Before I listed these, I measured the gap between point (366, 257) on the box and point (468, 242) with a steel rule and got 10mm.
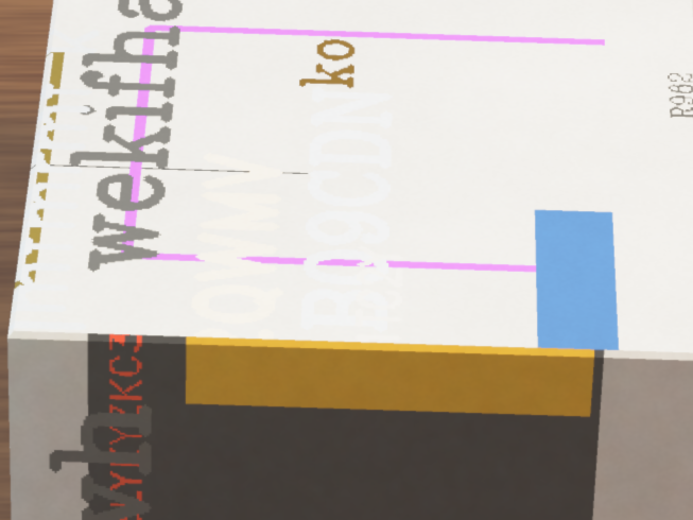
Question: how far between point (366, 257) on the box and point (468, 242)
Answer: 10mm.

